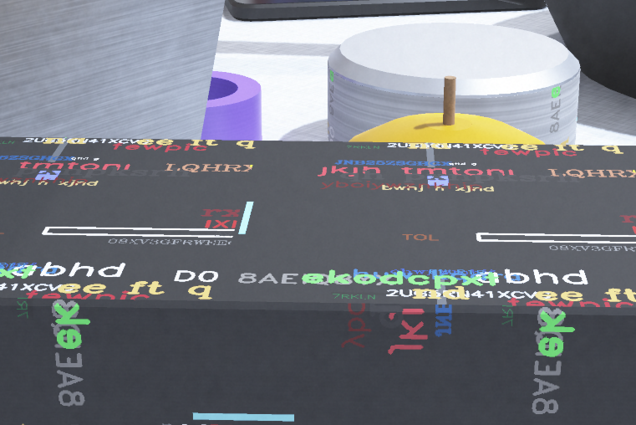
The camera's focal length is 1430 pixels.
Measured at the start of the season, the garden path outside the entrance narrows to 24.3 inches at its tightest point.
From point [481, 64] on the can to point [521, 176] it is 9.1 inches.
